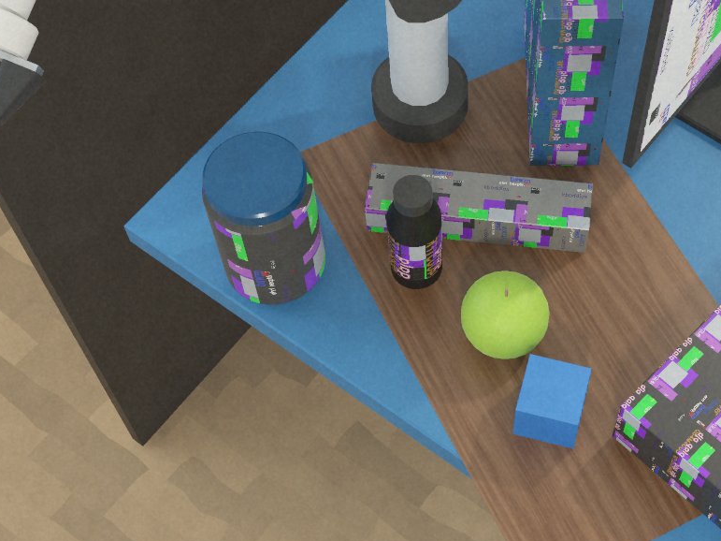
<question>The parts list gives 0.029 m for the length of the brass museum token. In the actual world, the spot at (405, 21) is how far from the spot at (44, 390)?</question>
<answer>1.079 m.</answer>
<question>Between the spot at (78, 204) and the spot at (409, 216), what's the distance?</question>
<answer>0.533 m.</answer>
